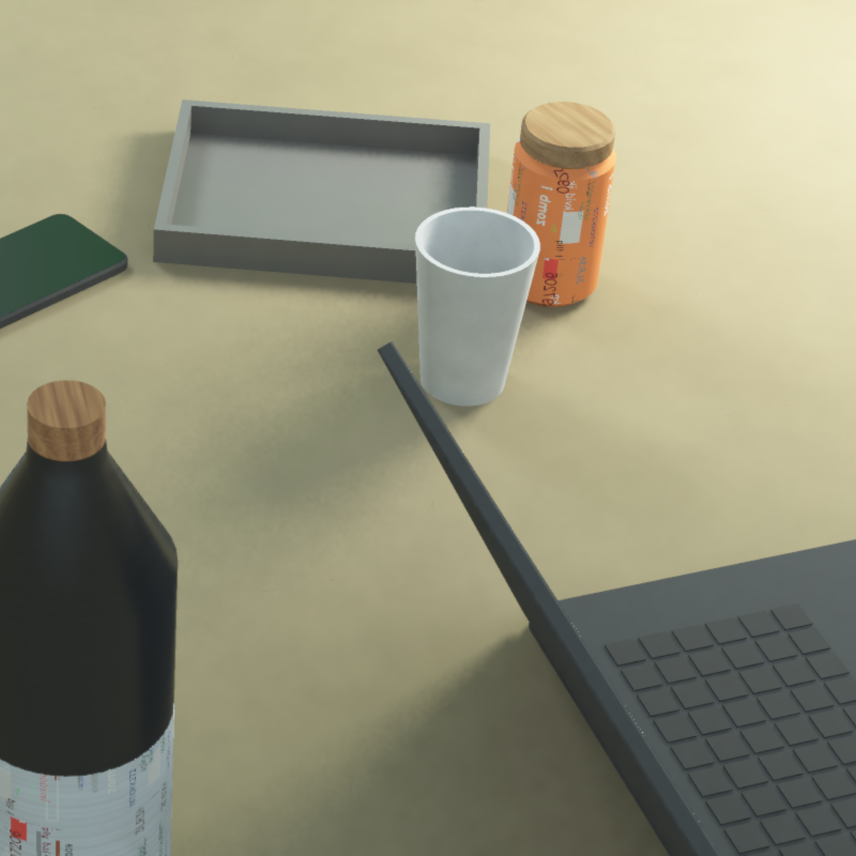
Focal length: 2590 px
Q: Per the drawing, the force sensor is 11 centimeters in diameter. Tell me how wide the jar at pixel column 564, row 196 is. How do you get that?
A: Depth ≈ 154.3 cm
Edge pixels: (508, 197), (607, 211)
Size in pixels = √((607 − 508)² + (211 − 197)²) = 100 px
Actual size = depth × size in pixels ÷ focal length = 154.3 × 100 ÷ 2590 = 6.0 cm
